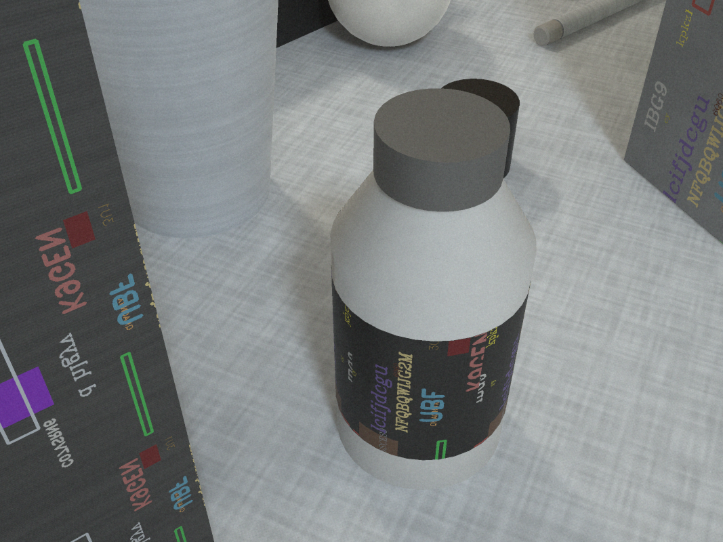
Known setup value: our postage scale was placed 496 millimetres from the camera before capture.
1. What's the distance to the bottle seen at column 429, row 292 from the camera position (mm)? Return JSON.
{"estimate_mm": 179}
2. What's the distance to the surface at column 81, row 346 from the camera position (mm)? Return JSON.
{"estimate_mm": 142}
